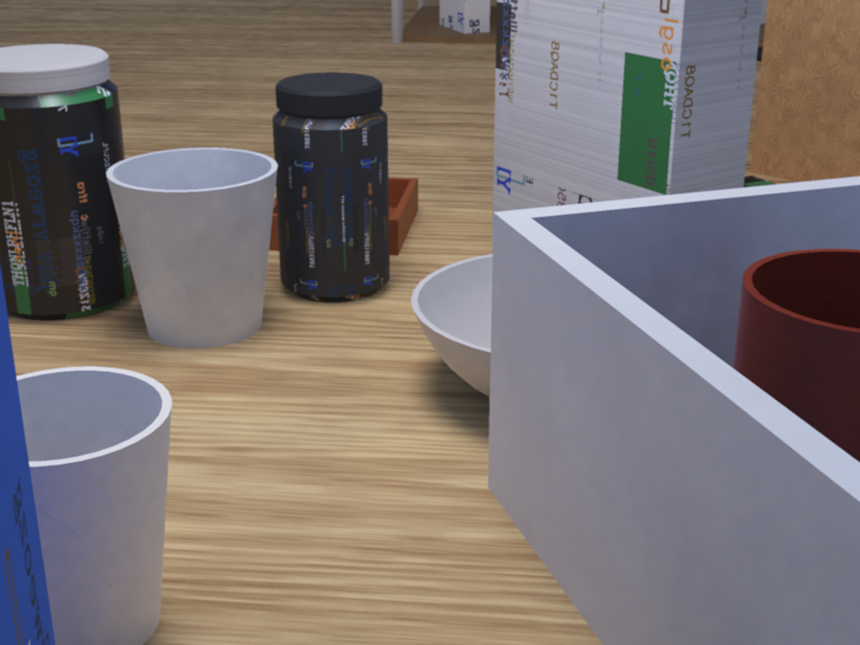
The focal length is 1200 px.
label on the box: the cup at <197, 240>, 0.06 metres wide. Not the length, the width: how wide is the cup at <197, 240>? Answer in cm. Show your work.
Actual span ≈ 6.0 cm (given)
Answer: 6.0 cm
